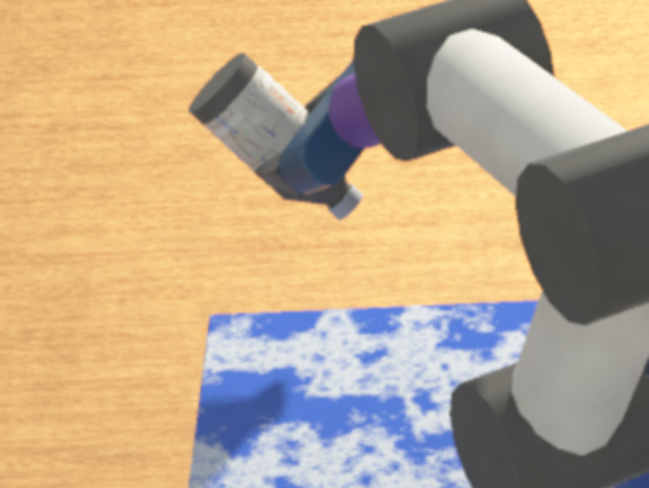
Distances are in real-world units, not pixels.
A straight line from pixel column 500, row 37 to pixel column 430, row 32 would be 0.05 m long.
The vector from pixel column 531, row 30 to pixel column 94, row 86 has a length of 2.27 m.
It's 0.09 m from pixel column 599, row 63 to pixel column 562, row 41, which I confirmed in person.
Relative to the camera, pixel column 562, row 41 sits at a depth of 4.07 m.
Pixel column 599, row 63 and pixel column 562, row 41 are 0.09 m apart.
